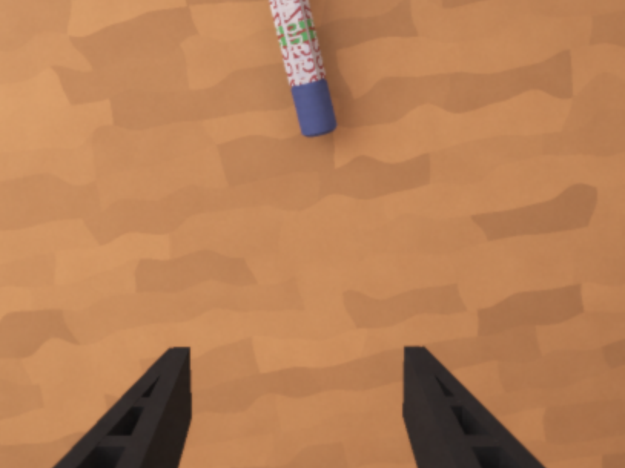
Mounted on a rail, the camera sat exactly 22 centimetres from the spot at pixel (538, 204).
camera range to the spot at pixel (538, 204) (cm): 22
